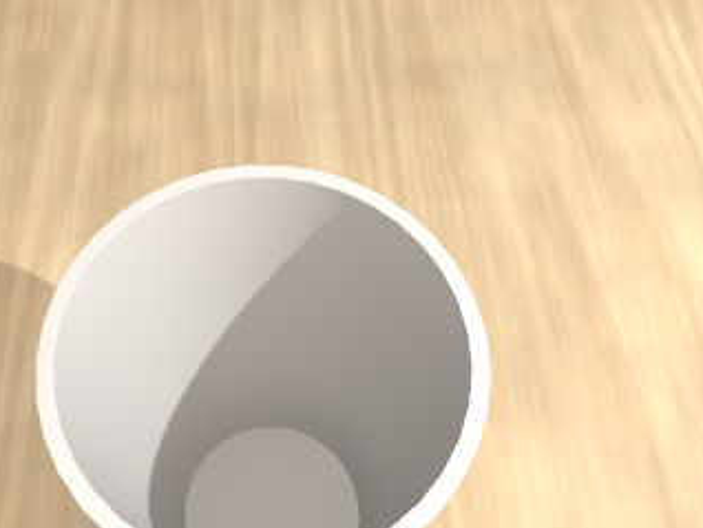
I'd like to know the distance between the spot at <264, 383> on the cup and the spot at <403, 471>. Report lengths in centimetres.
5.4
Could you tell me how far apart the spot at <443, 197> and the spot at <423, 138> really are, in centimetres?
2.6
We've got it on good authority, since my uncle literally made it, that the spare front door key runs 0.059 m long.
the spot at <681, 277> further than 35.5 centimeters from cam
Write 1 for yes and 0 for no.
0
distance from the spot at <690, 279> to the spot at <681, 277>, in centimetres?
0.3
